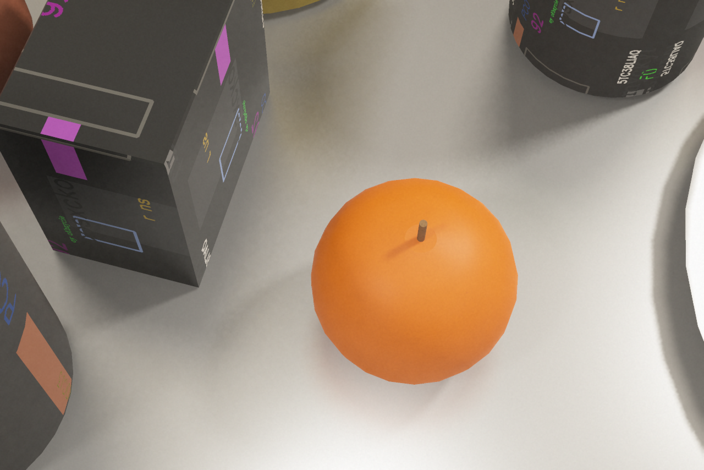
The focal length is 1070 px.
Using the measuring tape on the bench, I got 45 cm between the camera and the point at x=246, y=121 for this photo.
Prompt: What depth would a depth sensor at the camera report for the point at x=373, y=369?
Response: Roughly 38.9 cm

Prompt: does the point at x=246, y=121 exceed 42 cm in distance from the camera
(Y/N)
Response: Y

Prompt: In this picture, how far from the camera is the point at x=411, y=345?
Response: Roughly 37.2 cm

